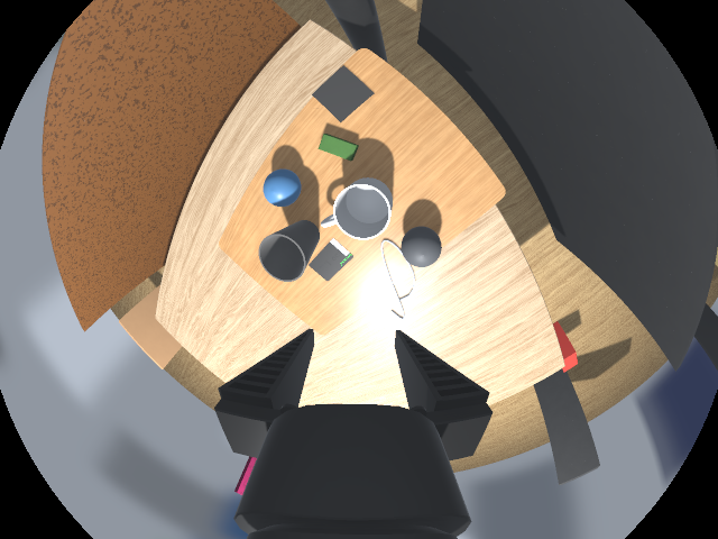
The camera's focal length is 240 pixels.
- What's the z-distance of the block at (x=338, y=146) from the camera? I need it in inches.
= 13.2
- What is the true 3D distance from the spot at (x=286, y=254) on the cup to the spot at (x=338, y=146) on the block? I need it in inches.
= 8.4
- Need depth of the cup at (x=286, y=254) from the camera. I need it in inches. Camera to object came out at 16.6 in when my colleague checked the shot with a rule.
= 16.6
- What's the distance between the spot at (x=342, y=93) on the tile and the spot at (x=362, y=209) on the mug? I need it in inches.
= 8.1
